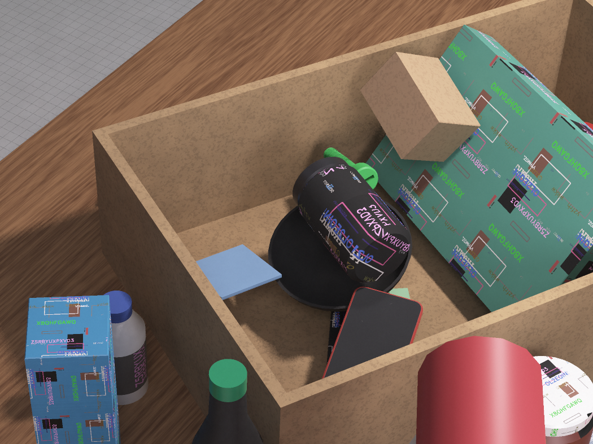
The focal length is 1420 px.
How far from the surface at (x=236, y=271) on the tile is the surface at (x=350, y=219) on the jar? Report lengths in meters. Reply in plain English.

I get 0.14 meters.

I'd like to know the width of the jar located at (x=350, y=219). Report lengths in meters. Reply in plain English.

0.07 meters wide.

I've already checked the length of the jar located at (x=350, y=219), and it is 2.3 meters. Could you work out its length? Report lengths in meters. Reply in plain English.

It looks closer to 0.14 meters, so I'd double-check that 2.3 meters.

